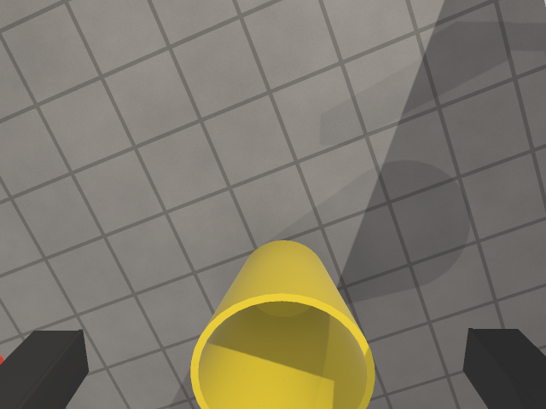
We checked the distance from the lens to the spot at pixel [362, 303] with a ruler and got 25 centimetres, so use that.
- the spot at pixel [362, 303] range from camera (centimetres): 25
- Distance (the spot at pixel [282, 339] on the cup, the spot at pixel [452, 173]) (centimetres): 13
